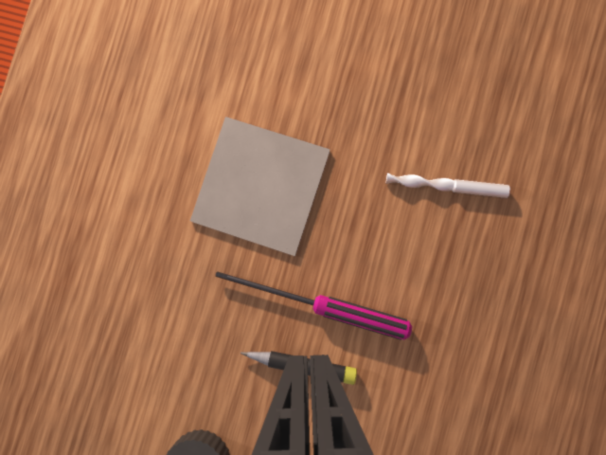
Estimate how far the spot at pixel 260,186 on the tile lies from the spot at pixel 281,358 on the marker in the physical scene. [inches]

5.6

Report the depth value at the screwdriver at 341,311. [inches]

14.4

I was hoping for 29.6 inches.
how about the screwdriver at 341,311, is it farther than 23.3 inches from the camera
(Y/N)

N

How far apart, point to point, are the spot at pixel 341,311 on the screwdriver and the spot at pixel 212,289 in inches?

4.3

